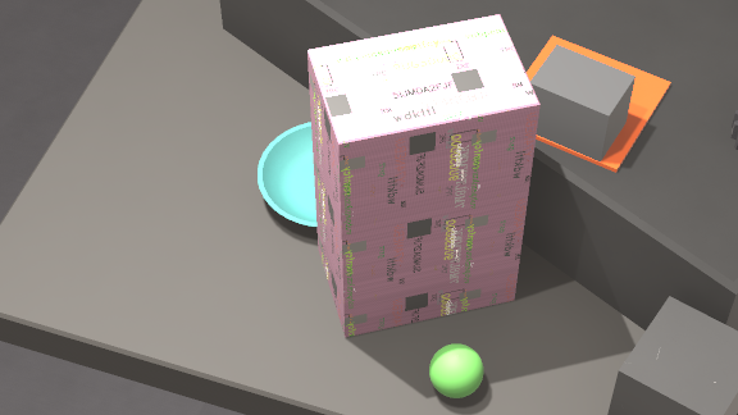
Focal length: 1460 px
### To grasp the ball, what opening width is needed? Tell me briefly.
Somewhere near 2.7 cm.

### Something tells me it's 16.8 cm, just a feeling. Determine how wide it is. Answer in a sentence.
My estimate is 2.7 cm.

